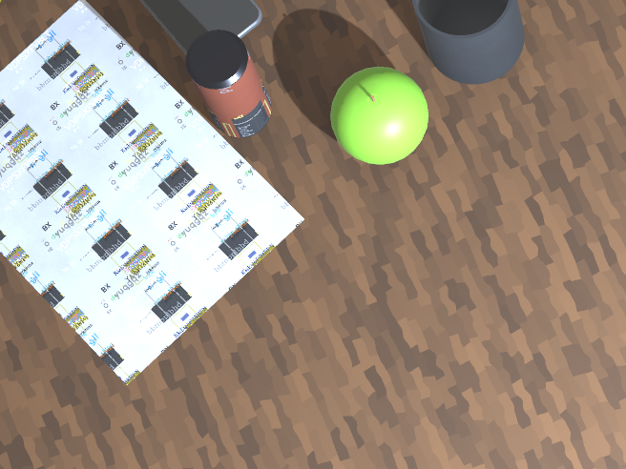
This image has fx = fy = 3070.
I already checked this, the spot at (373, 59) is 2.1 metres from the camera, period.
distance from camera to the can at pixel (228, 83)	2 metres
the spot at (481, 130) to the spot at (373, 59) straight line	0.1 metres
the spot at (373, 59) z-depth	2.1 metres
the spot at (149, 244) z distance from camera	2.1 metres
